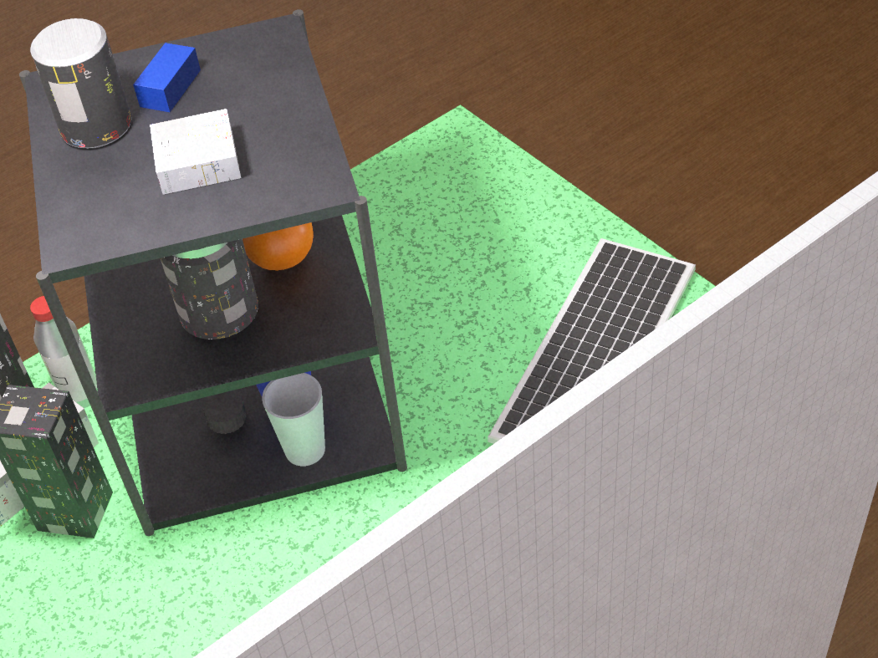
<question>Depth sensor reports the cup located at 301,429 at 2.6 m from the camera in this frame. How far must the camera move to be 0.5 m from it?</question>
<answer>2.1 m</answer>
